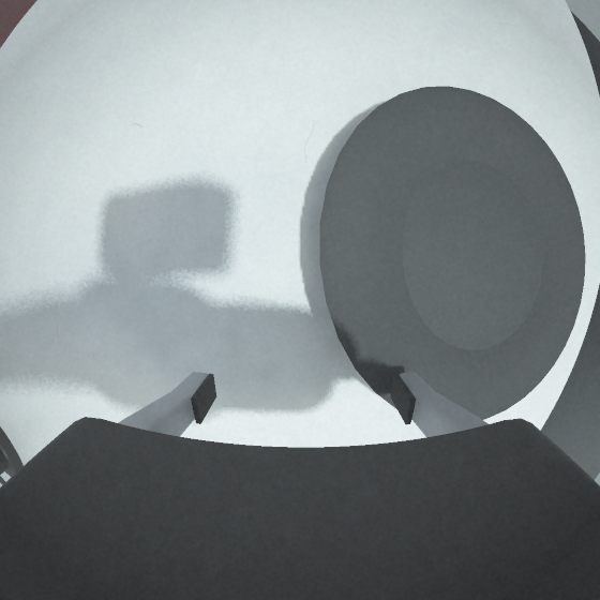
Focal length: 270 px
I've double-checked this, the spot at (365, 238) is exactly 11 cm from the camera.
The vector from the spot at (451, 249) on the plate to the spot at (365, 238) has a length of 4.9 cm.
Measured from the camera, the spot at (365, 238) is 11 cm away.
